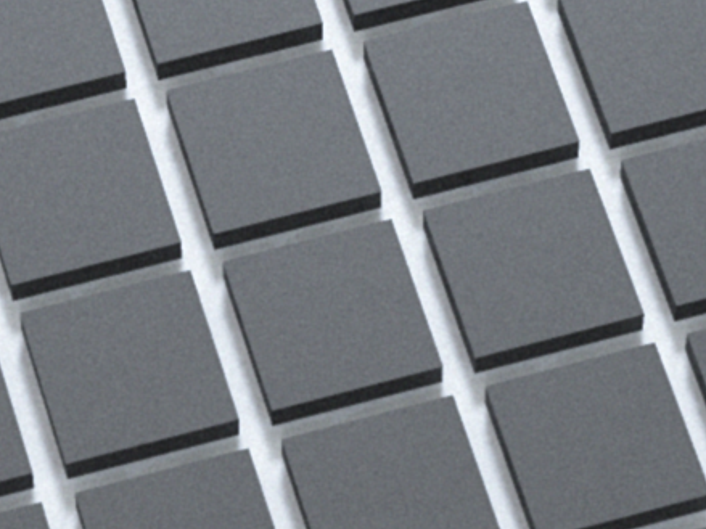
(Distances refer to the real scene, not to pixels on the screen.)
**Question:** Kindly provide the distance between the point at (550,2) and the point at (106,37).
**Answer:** 0.042 metres.

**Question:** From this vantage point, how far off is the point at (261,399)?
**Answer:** 0.477 metres.

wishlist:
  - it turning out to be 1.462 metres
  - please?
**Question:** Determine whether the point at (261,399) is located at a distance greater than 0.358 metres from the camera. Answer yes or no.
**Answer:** Yes.

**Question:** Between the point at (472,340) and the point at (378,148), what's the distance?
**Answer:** 0.024 metres.

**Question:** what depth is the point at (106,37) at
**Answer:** 0.492 metres.

